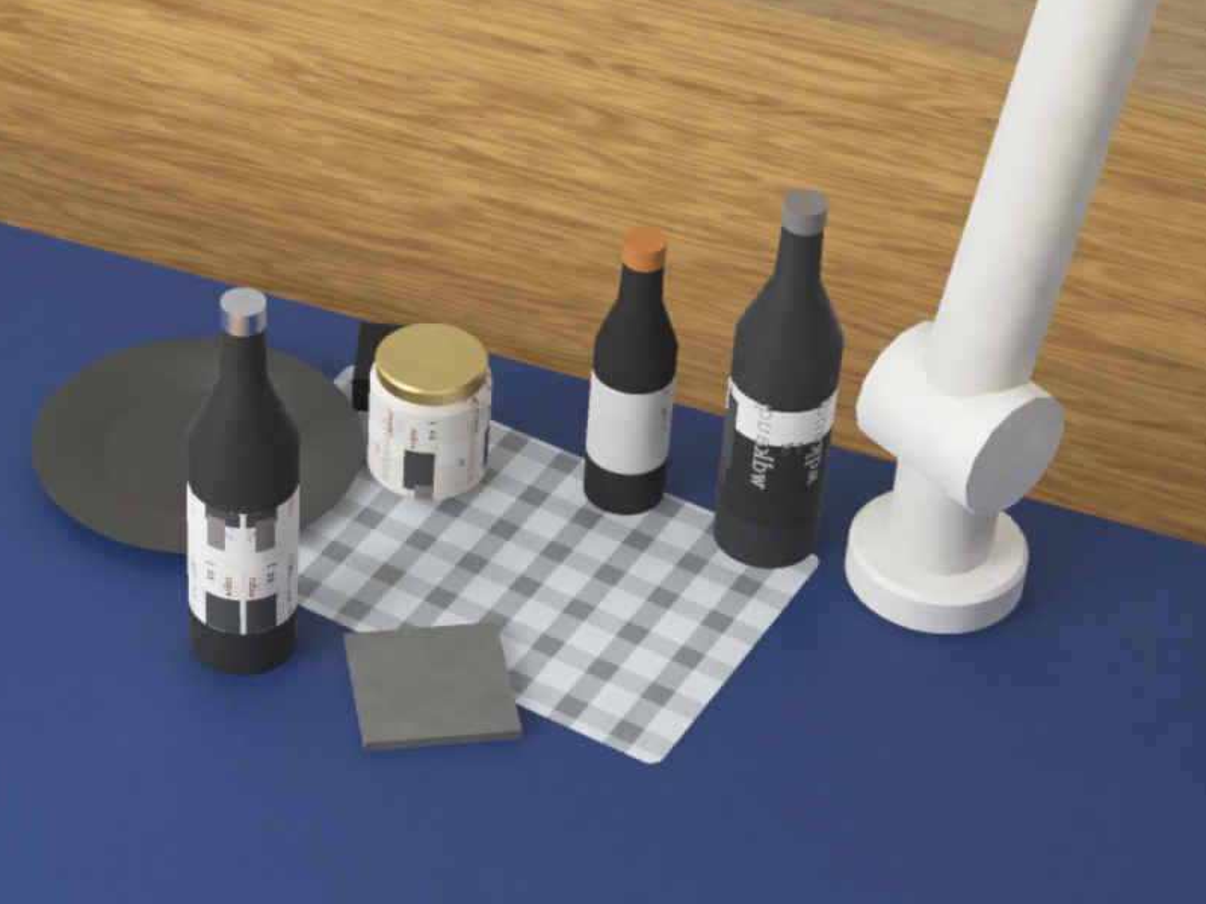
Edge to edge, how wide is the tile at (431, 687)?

0.11 metres

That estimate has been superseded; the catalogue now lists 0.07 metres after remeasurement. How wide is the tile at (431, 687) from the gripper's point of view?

0.07 metres

